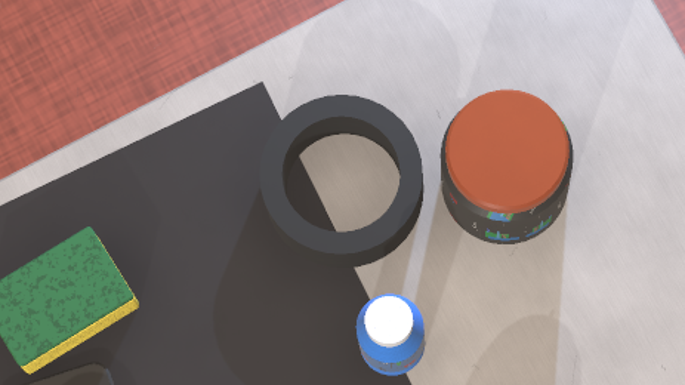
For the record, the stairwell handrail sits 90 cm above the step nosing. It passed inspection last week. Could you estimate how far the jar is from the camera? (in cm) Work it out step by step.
True size ≈ 8.1 cm
Edges: (441, 166), (571, 166)
Apparent size = 571 - 441 = 130 px
Focal length ≈ 2660 px
Depth = focal length · true size / apparent size = 2660 · 8.1 / 130 = 165.7 cm
